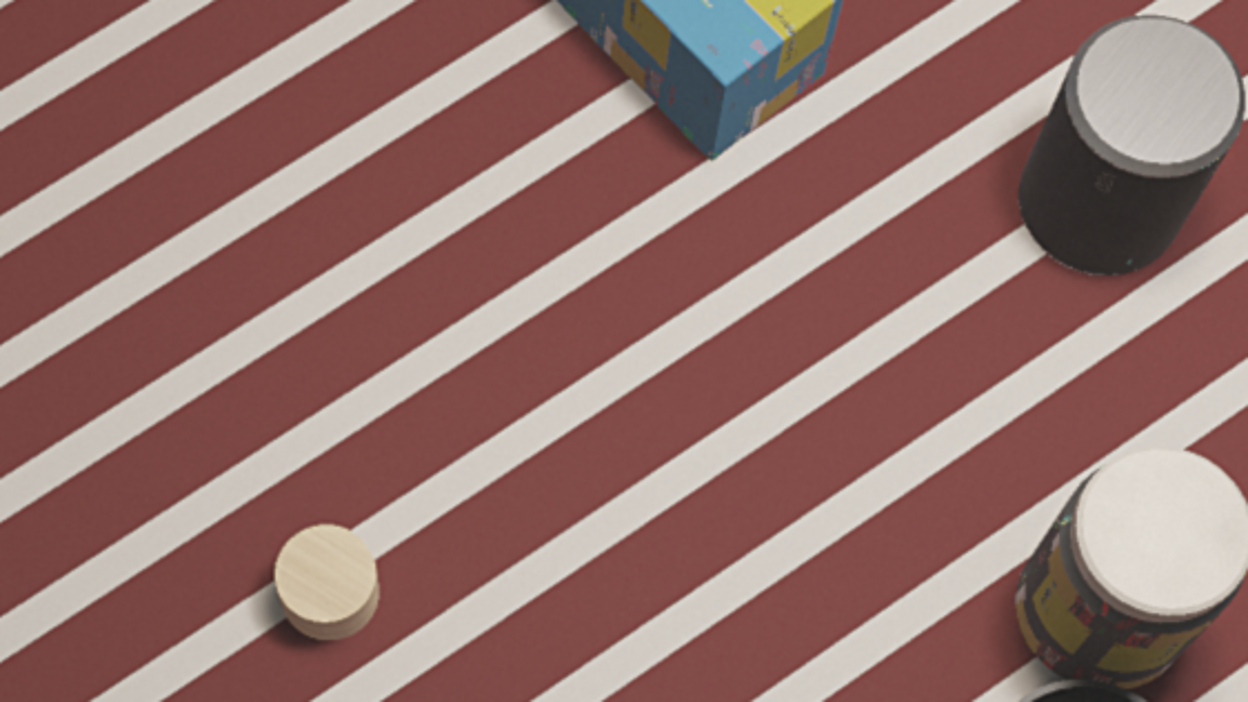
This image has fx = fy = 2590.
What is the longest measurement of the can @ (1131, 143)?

0.121 m

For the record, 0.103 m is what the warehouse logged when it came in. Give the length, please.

0.103 m

